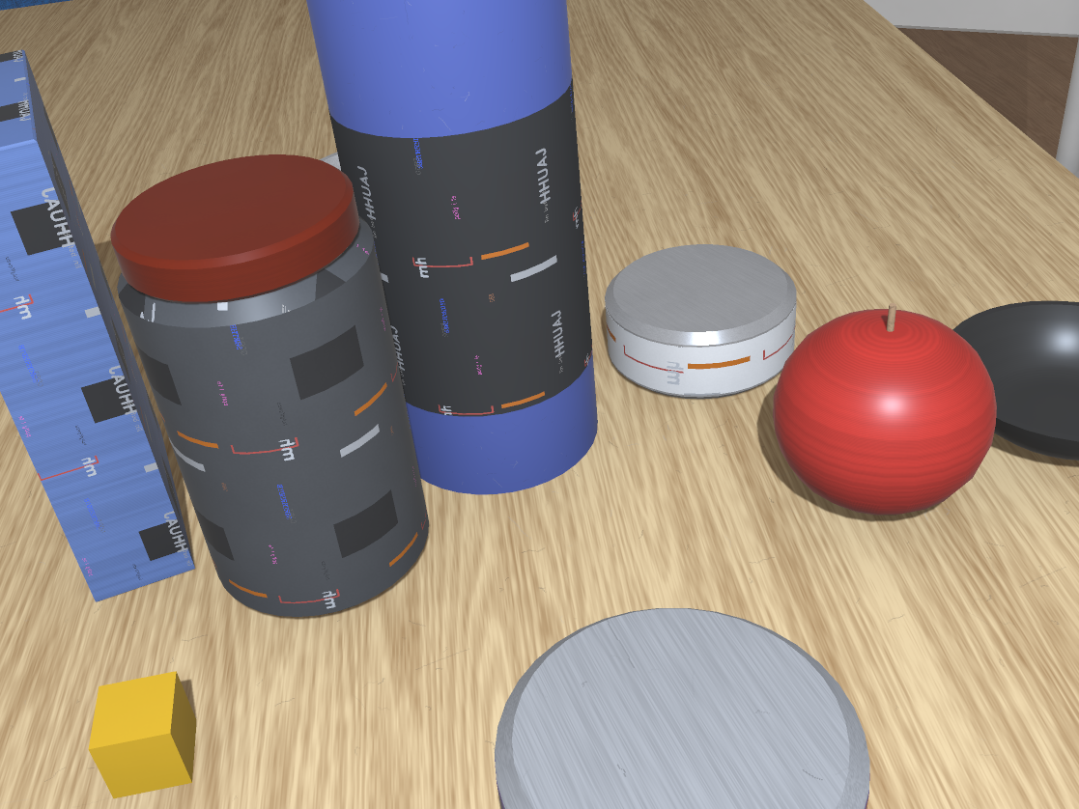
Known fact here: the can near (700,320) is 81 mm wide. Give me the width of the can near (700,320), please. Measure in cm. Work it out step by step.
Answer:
Real size = 8.1 cm (from the question)
There's nothing to calculate: the width is 8.1 cm.
